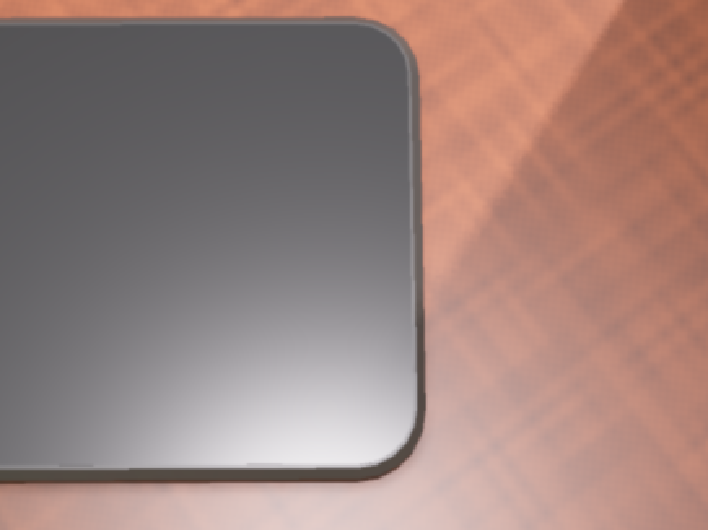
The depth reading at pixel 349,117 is 26.4 cm.
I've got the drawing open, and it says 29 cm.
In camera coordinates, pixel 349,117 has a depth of 29 cm.
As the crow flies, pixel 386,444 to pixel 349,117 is 5.7 cm.
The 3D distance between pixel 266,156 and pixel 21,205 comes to 4.2 cm.
